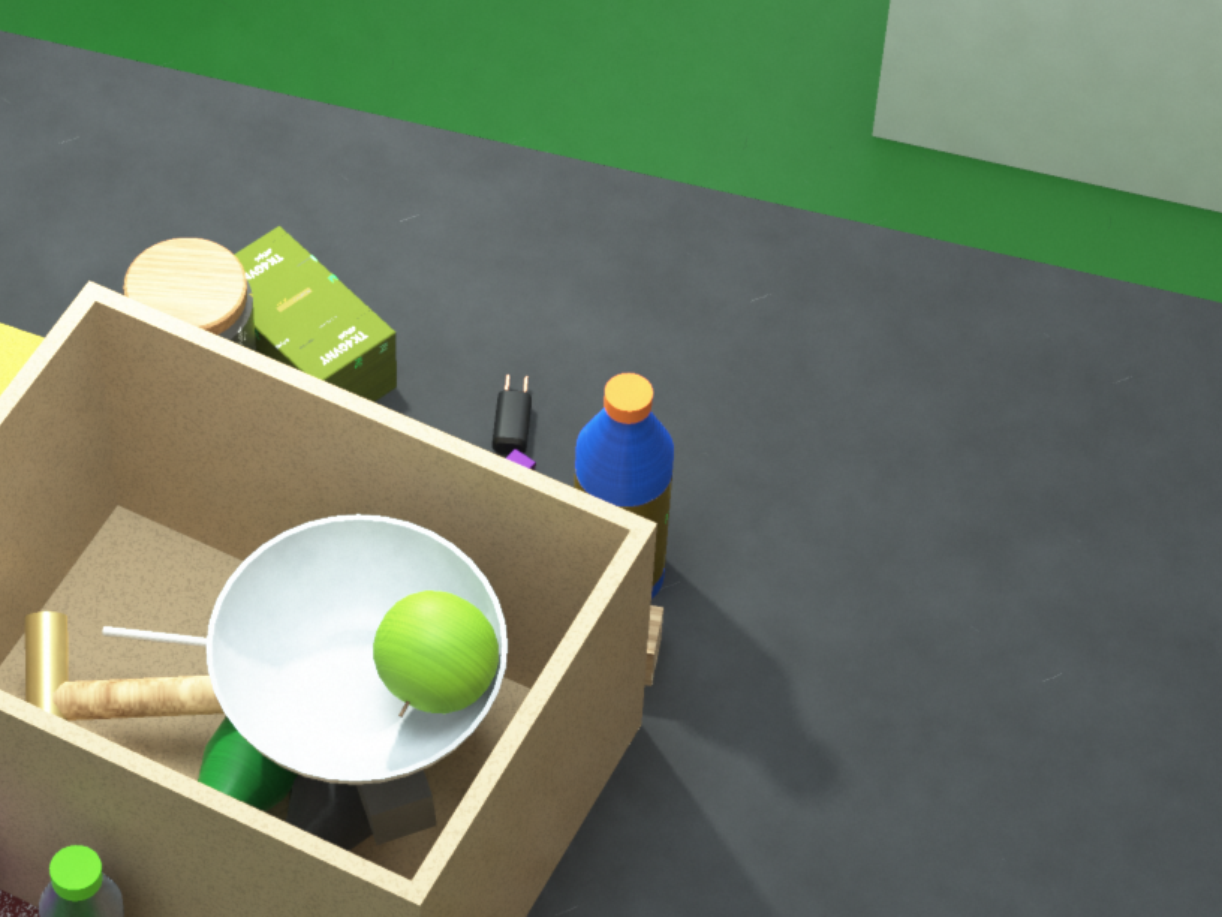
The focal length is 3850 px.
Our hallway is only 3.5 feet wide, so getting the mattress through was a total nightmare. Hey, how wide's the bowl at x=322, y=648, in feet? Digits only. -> 0.6
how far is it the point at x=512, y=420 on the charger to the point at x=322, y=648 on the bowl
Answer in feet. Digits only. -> 1.1
